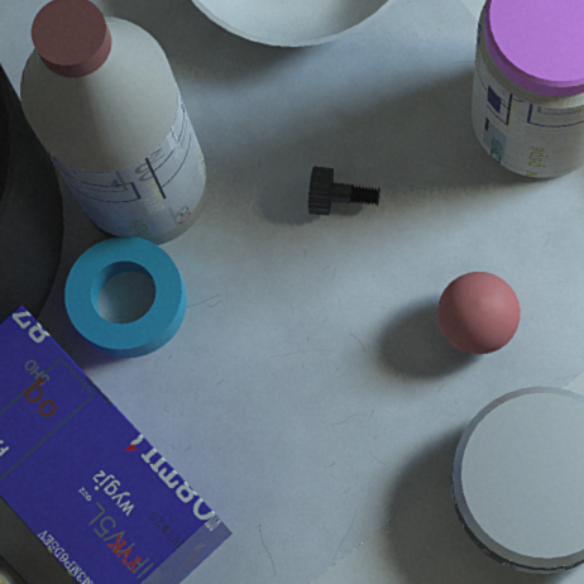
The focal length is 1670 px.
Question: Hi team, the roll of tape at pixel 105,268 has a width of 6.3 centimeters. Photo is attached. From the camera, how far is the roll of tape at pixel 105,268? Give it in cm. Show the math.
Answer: True size = 6.3 cm (from the question)
Edge pixels: (74, 323), (178, 271)
Apparent size = √((178 − 74)² + (323 − 271)²) = 116 px
Depth = focal length × true size ÷ apparent size = 1670 × 6.3 ÷ 116 = 90.7 cm
